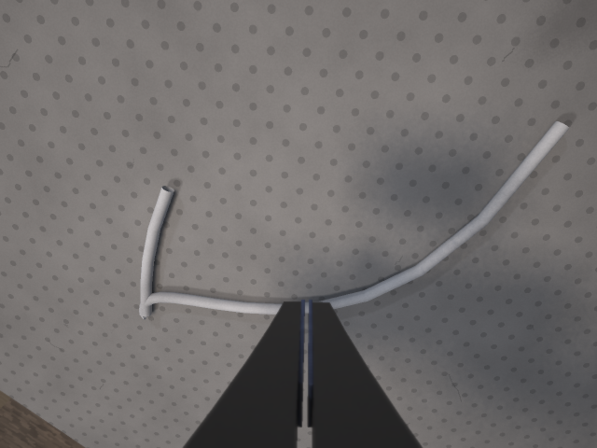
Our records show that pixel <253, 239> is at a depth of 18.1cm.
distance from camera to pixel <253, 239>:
18.1cm.
